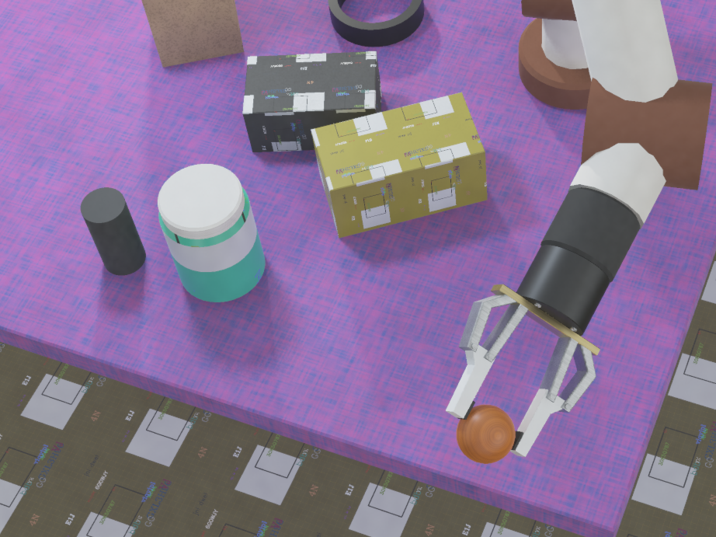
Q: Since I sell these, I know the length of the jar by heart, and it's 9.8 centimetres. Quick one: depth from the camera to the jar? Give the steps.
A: Real span ≈ 9.8 cm (your figure)
Edges: (191, 165), (228, 300)
Span in the image = √((228 - 191)² + (300 - 165)²) = 140 px
Focal length ≈ 1410 px
Distance from the camera = focal length × real span / span in the image = 1410 × 9.8 / 140 = 98.7 cm
